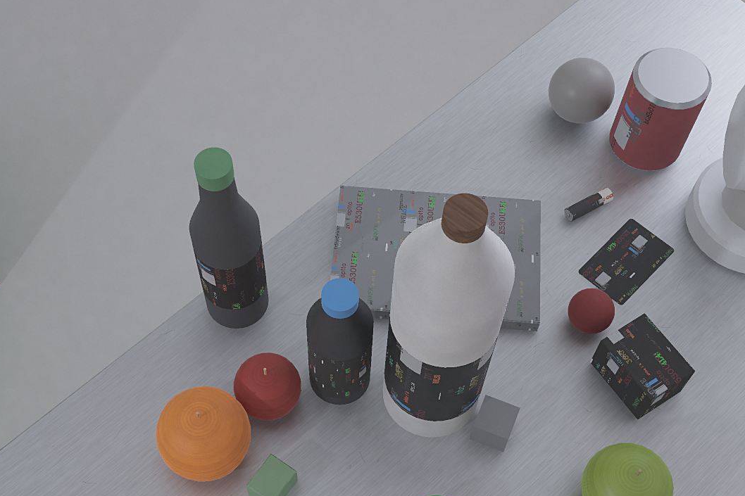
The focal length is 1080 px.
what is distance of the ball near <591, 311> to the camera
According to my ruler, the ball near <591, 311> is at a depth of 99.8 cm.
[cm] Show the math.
Depth = 99.8 cm (your figure)
No estimate is needed, so the answer is 99.8 cm.
